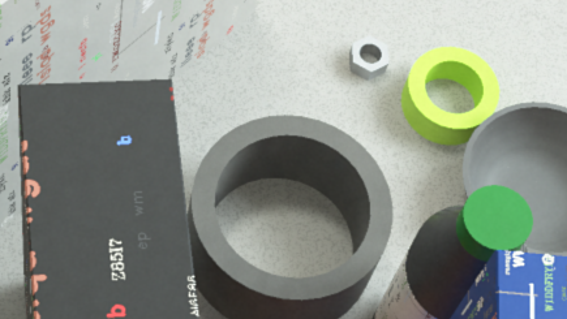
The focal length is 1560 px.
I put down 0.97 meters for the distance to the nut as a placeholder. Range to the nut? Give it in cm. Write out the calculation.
Actual size: about 2.0 cm
Opposite edges: (349, 57), (387, 57)
Apparent size = 387 - 349 = 38 px
Depth = focal length * actual size / apparent size = 1560 * 2.0 / 38 = 82.1 cm
